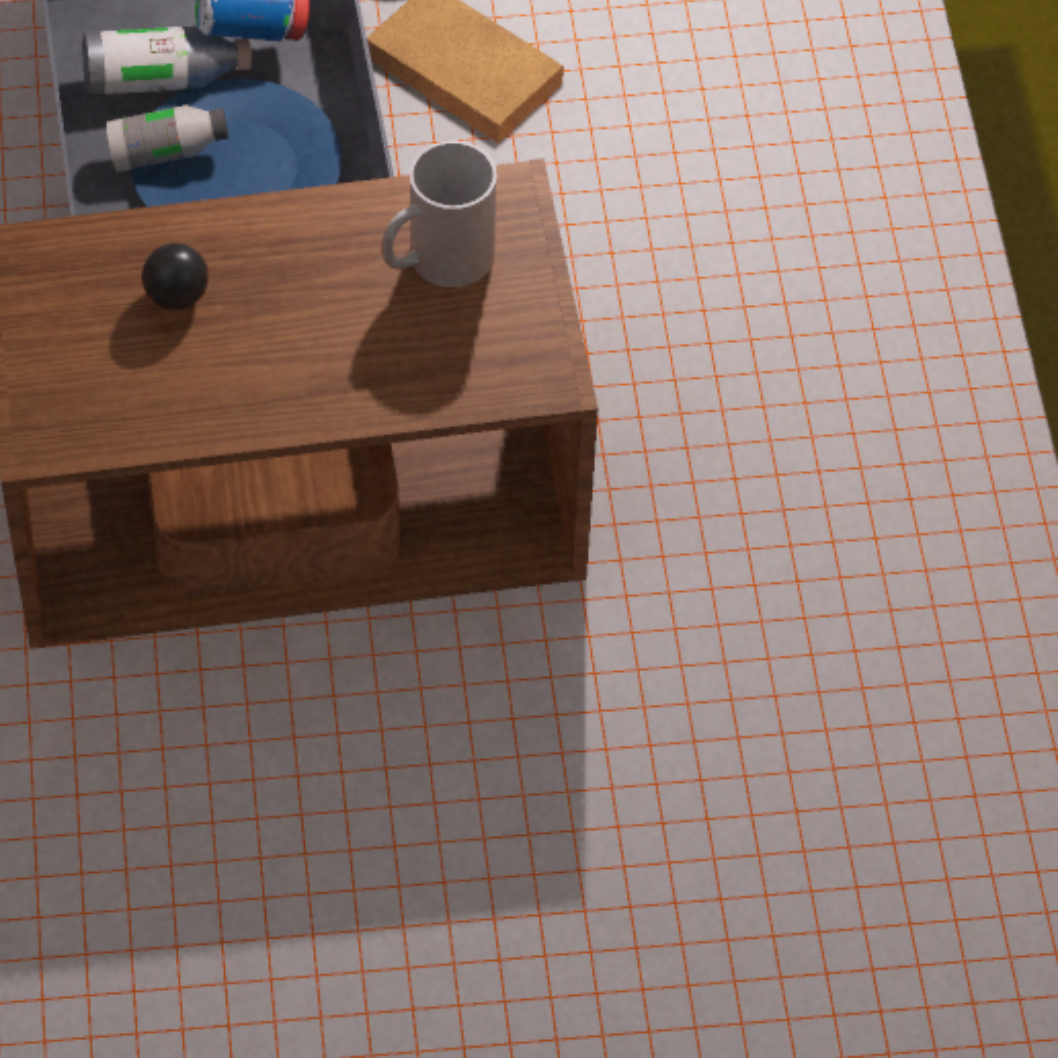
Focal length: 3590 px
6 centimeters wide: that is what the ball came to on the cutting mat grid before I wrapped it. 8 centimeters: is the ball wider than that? No.
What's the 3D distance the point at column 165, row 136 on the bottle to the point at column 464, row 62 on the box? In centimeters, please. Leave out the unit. 34
